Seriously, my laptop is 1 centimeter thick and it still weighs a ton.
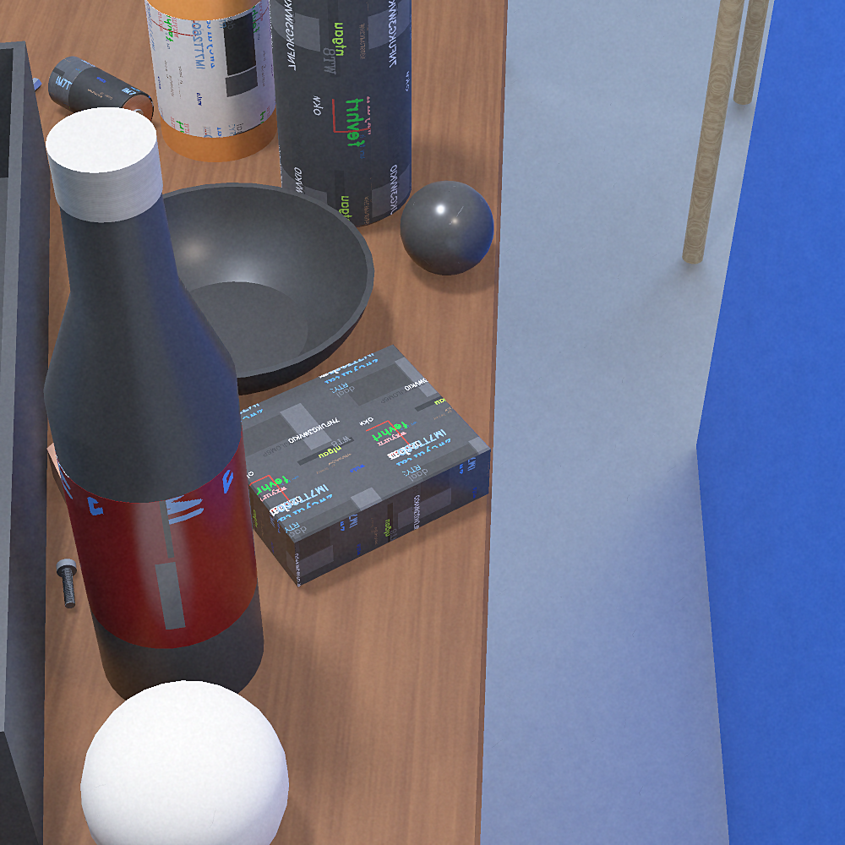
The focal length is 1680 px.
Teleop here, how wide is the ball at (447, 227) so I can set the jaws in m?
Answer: I'd say 0.042 m.
